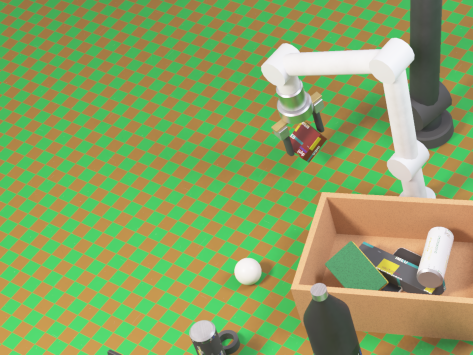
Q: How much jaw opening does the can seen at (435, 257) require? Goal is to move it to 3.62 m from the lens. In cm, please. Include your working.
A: Distance from the camera ≈ 300.6 cm
Edge pixels: (422, 254), (448, 260)
Apparent size = √((448 − 422)² + (260 − 254)²) = 27 px
Focal length ≈ 1500 px
Actual size = distance from the camera × apparent size ÷ focal length = 300.6 × 27 ÷ 1500 = 5.4 cm
